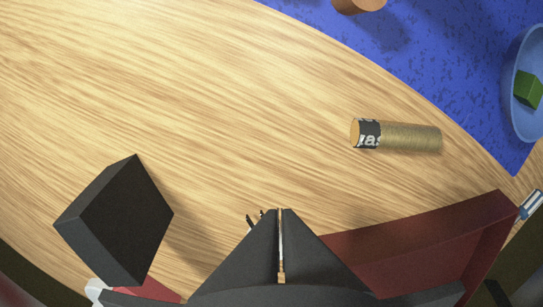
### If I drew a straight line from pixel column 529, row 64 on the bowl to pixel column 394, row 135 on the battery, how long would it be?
179 millimeters

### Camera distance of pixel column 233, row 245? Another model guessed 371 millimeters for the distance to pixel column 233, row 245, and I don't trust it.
229 millimeters

